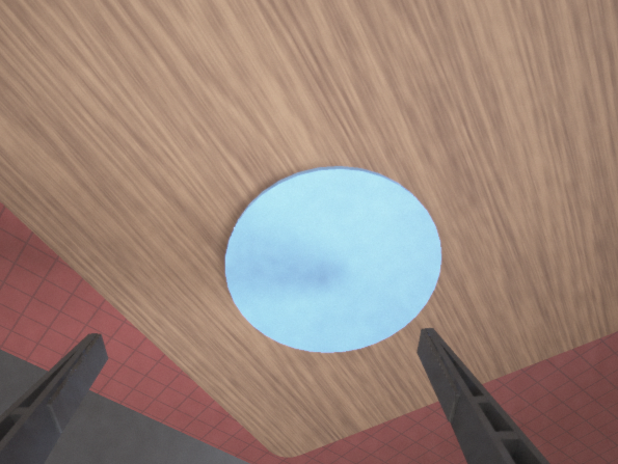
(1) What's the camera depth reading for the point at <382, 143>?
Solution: That's 12.6 cm.
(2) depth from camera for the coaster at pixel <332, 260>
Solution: Looks like 14.3 cm.
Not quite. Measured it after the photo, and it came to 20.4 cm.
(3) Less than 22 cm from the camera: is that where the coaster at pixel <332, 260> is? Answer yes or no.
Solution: Yes.
